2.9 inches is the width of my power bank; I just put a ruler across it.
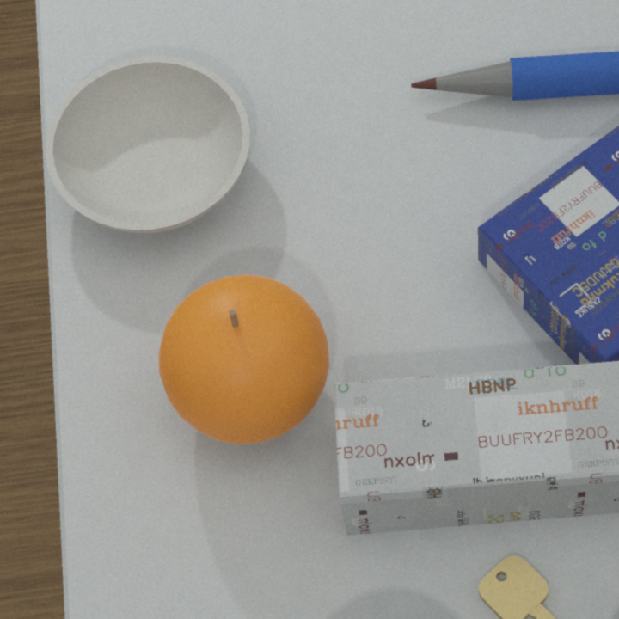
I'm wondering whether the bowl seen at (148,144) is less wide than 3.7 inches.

yes

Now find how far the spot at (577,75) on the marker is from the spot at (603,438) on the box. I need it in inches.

6.9

